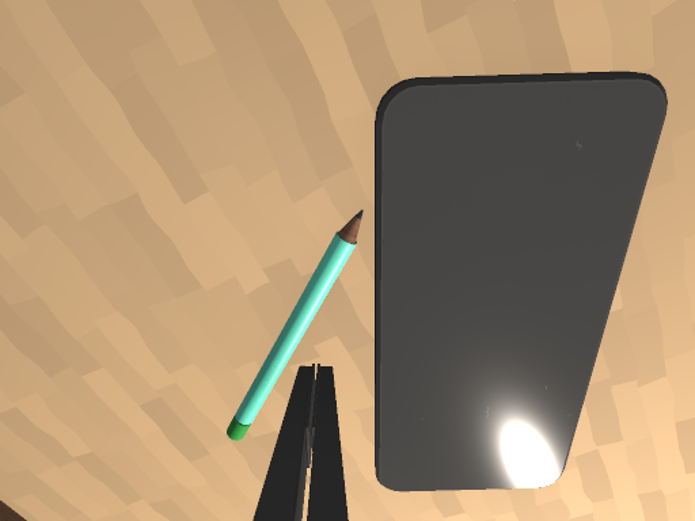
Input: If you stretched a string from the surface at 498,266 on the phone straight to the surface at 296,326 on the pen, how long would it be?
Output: As the crow flies, the surface at 498,266 on the phone to the surface at 296,326 on the pen is 2.6in.
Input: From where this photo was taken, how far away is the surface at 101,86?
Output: Measured from the camera, the surface at 101,86 is 4.5in away.
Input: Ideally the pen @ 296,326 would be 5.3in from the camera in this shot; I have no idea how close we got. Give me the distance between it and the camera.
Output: The camera is separated from the pen @ 296,326 by 5.6in.
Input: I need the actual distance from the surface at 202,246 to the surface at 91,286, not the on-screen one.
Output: Measured point to point, the surface at 202,246 and the surface at 91,286 are 1.6in apart.
